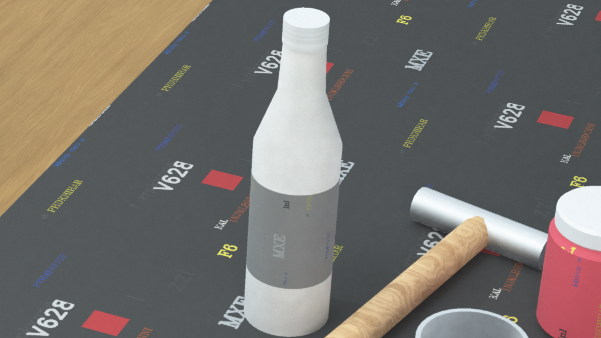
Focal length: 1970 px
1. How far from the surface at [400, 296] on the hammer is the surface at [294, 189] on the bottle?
0.13 metres
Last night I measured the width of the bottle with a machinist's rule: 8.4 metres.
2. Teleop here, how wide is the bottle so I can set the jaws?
About 0.06 metres, going by the photo. Is 8.4 metres a typo?
